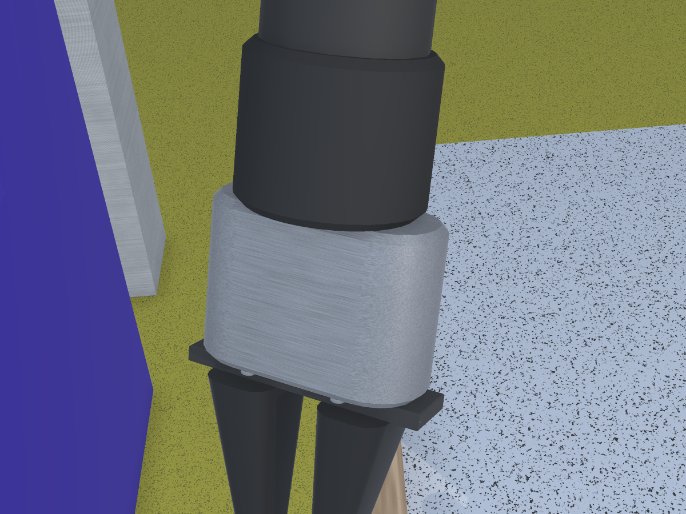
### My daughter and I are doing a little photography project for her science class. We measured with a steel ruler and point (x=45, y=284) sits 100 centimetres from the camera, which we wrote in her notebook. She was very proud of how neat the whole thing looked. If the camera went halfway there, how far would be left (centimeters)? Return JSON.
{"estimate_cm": 50}

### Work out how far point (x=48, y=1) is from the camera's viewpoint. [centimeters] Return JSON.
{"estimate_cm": 108.4}

